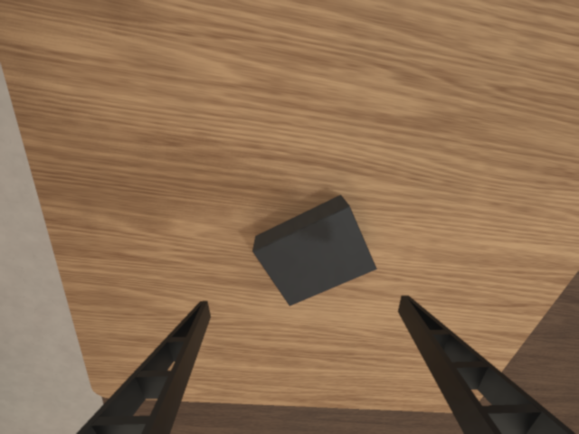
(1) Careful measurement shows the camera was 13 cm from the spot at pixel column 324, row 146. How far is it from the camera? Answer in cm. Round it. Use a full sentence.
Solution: The distance between the lens and the spot at pixel column 324, row 146 is 13 cm.
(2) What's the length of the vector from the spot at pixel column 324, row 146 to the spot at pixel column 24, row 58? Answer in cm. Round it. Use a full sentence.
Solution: Between the spot at pixel column 324, row 146 and the spot at pixel column 24, row 58, the distance is 15 cm.
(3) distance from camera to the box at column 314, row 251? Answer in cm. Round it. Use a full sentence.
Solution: The z-distance from the camera to the box at column 314, row 251 is 13 cm.
